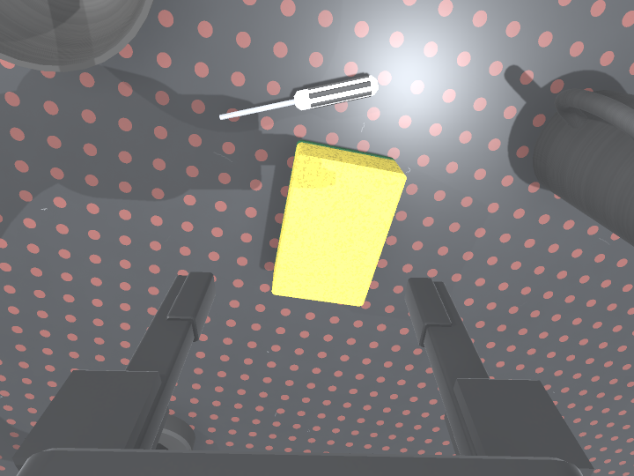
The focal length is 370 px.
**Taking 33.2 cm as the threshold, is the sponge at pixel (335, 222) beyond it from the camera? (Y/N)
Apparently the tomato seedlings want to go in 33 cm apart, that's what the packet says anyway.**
N

